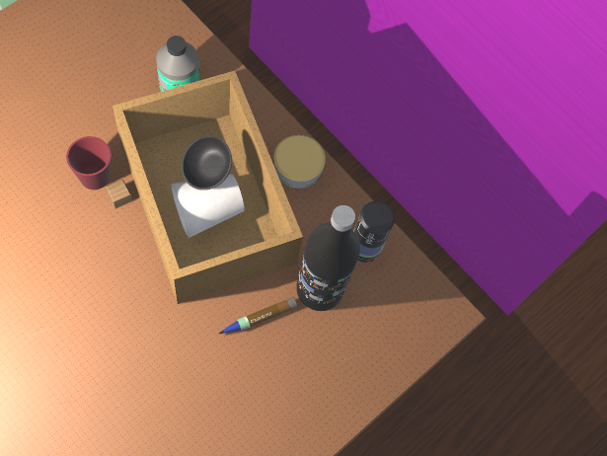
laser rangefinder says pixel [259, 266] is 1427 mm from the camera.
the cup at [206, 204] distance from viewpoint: 1421 mm.
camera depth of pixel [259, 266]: 1427 mm.
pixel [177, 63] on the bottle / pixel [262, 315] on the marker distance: 422 mm.
